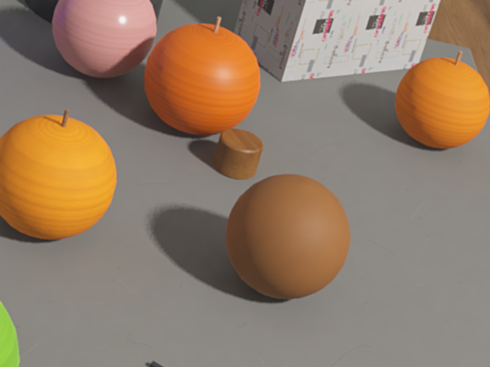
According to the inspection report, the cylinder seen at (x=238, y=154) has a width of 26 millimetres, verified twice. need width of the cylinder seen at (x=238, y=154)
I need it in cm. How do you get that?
Real size ~ 2.6 cm, as given
So the width is 2.6 cm.
